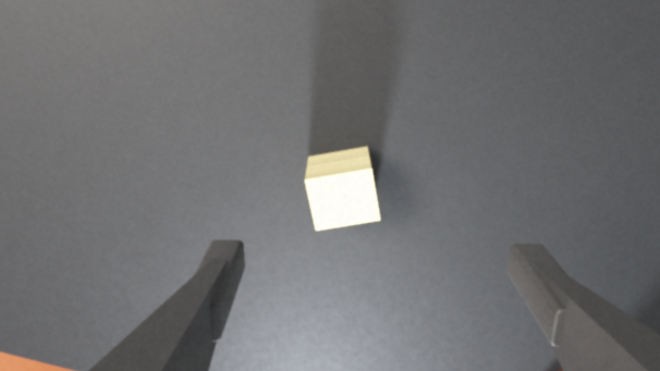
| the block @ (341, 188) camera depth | 0.31 meters |
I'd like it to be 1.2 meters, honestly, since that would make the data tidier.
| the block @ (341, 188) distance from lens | 0.31 meters |
